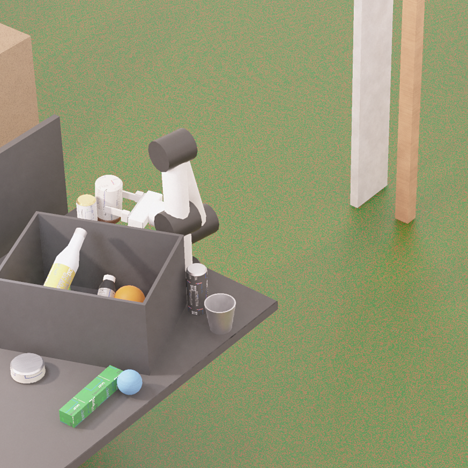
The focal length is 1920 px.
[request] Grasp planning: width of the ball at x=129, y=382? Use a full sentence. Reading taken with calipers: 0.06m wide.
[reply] The physical width of the ball at x=129, y=382 comes out to 0.06m.
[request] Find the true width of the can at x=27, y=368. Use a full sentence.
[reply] The can at x=27, y=368 measures 0.08m across.
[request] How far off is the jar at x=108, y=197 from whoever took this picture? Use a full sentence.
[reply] Seen from the camera, the jar at x=108, y=197 lies at a depth of 5.16m.
